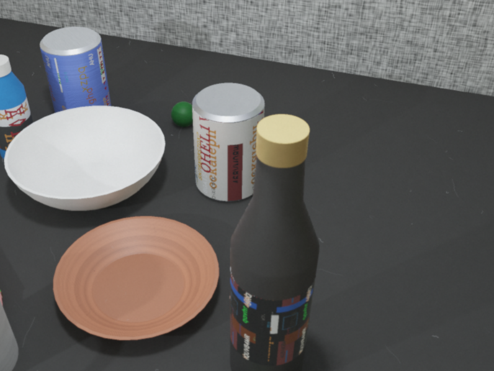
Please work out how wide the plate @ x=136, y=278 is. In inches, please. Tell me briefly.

Maybe 5.9 in.

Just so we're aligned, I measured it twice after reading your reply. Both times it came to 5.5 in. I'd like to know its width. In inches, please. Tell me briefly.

5.5 in, going by the figure you gave.

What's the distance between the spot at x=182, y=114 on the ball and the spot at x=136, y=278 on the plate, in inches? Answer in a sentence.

I get 9.5 in.

